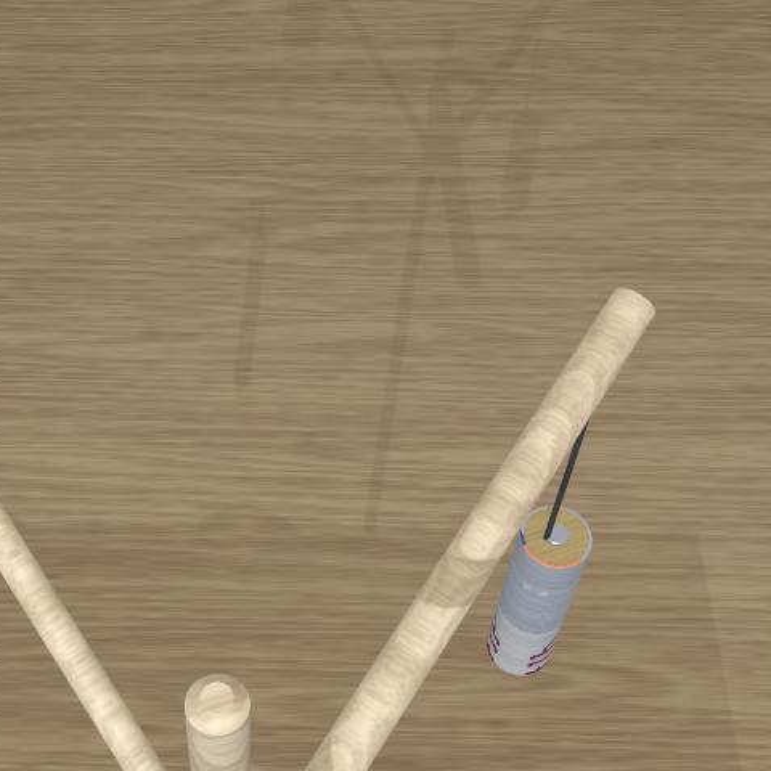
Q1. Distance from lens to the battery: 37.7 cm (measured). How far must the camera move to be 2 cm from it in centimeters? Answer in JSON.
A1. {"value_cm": 35.7}

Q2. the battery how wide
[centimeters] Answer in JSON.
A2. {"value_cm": 1.7}

